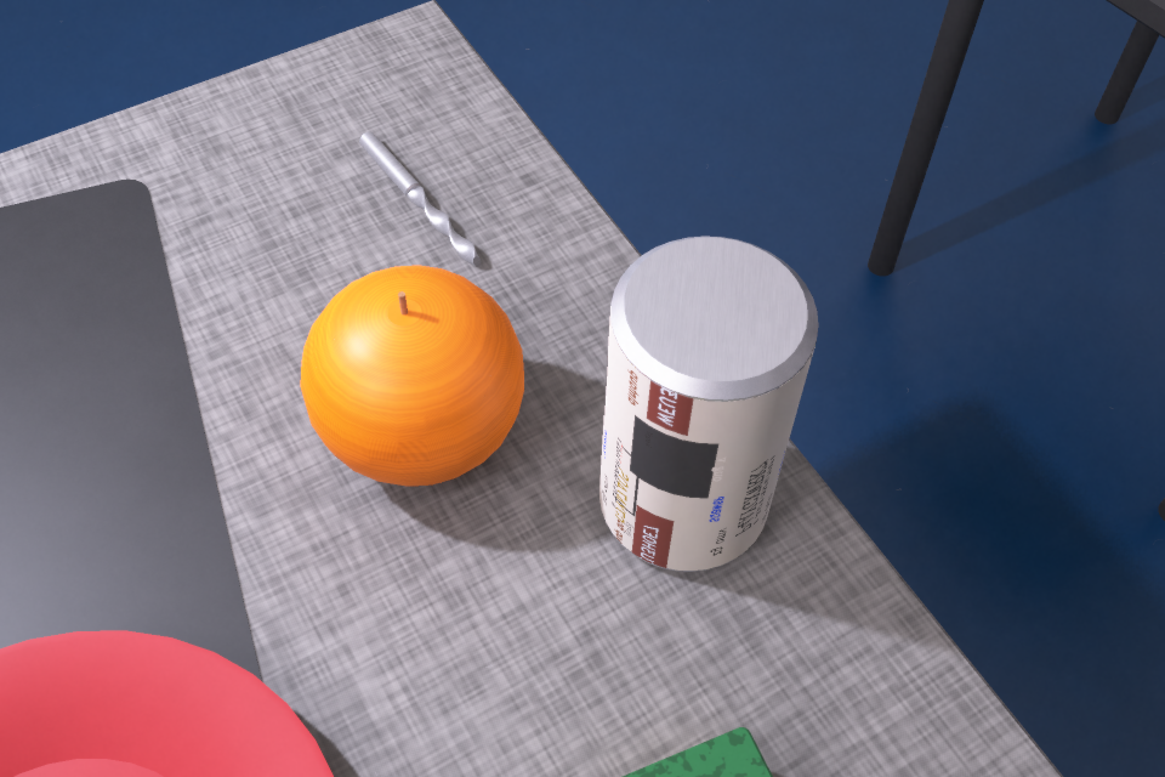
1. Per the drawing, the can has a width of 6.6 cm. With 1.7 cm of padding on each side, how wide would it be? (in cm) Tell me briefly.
Going by the figure you gave, it's 10 cm.
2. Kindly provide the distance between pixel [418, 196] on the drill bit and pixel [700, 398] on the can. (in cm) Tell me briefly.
25.7 cm
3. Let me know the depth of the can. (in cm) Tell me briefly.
The camera is 41.4 cm from the can.
